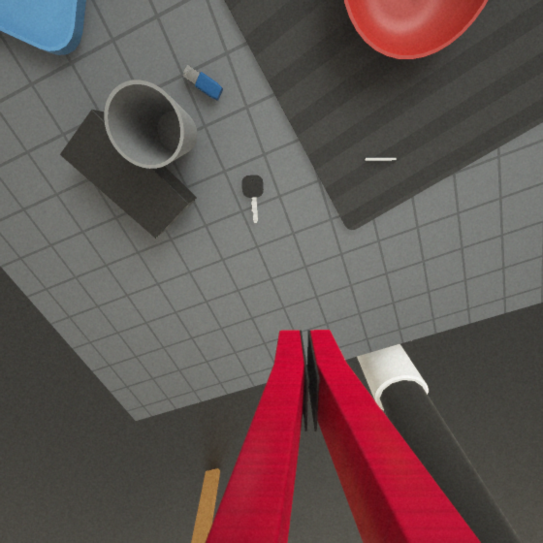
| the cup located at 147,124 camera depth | 11.6 inches |
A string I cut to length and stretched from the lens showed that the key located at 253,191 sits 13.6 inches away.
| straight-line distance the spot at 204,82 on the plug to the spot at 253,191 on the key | 4.9 inches |
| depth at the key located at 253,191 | 13.6 inches |
